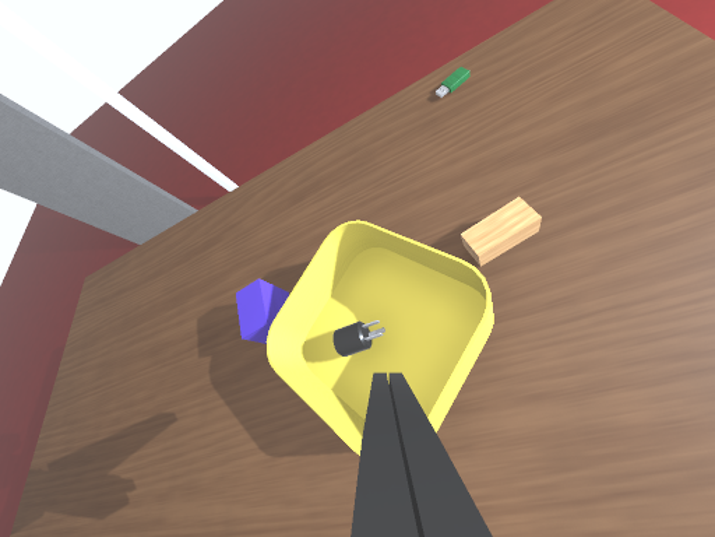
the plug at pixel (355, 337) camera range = 0.27 meters.
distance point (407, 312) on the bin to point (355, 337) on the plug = 0.058 meters.
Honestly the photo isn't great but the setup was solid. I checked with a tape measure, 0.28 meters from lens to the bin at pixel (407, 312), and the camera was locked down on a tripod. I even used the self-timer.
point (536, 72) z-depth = 0.319 meters.
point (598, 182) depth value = 0.251 meters.
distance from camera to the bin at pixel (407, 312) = 0.28 meters.
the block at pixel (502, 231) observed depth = 0.247 meters.
